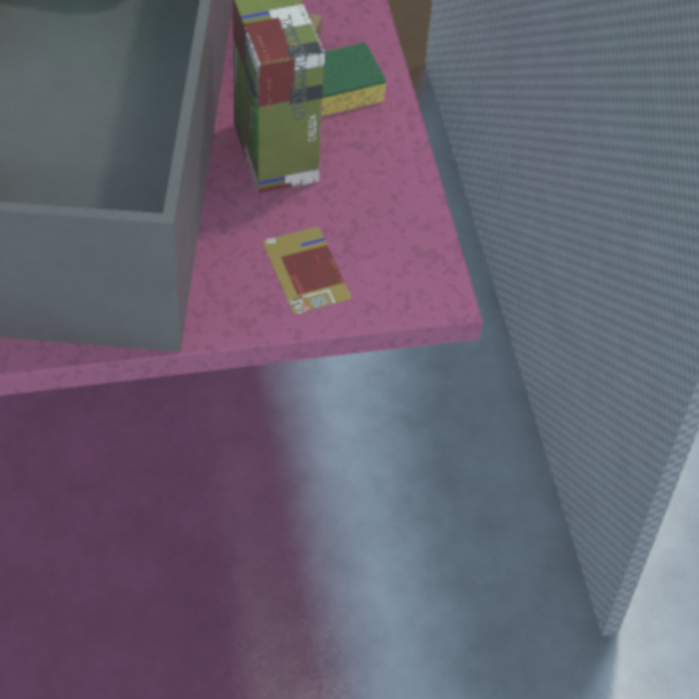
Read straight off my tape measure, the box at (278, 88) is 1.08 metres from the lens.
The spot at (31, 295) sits 1.04 metres from the camera.
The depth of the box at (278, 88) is 1.08 metres.
